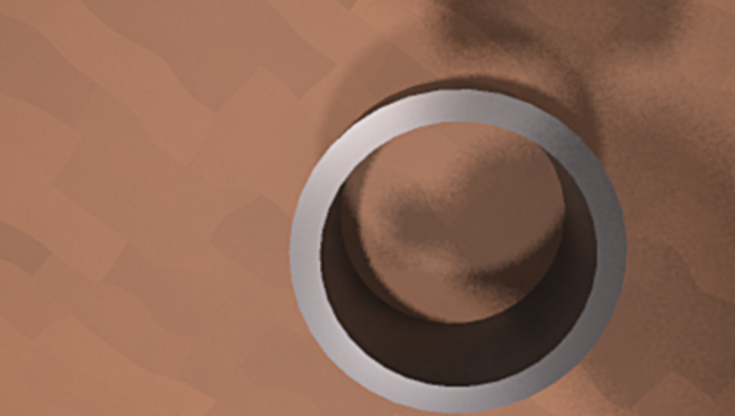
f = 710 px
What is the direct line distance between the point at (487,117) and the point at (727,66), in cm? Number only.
9.6
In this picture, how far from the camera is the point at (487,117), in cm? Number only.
18.3
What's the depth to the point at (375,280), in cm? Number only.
24.6
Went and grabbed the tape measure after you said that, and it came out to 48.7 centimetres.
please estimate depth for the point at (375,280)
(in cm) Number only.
48.7
